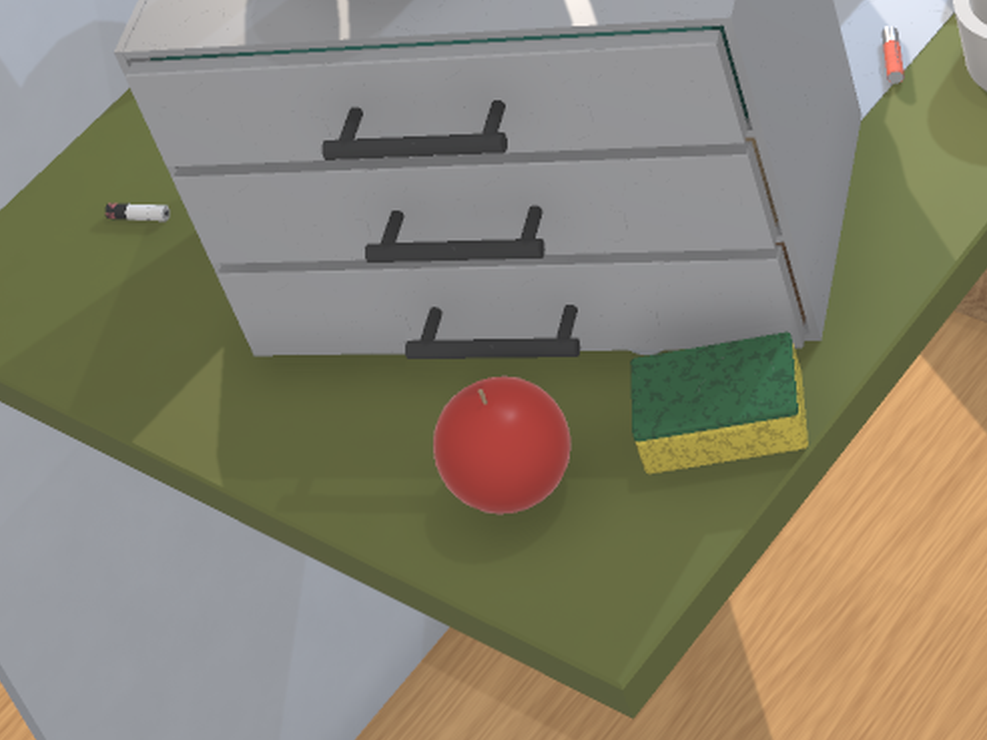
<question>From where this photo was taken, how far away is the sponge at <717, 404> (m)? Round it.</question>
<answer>1.6 m</answer>
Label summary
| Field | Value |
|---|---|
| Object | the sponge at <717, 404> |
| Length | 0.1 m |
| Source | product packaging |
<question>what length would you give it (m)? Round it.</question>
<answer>0.1 m</answer>
